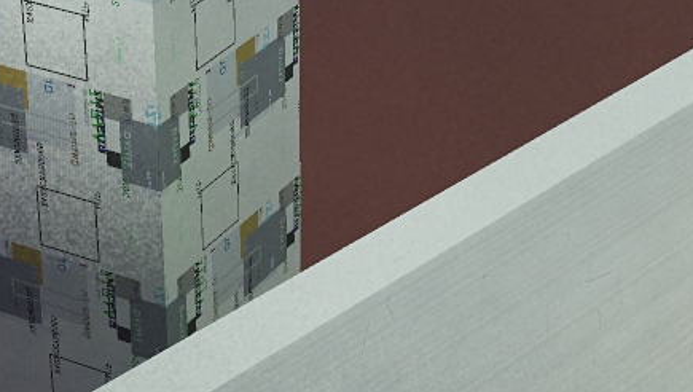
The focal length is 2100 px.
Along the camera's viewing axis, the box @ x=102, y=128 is 20 inches out.
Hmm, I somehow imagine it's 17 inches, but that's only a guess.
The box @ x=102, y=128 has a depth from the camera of 20 inches.
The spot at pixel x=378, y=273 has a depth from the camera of 13 inches.
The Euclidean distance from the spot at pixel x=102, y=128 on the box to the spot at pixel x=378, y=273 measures 8 inches.
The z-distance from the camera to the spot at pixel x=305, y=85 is 100 inches.
